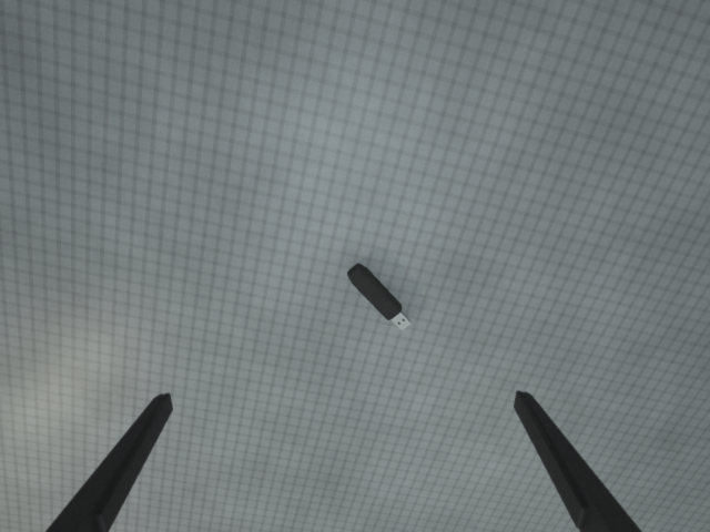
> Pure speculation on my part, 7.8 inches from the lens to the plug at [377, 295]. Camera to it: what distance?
10.6 inches
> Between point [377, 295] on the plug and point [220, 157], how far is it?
4.8 inches
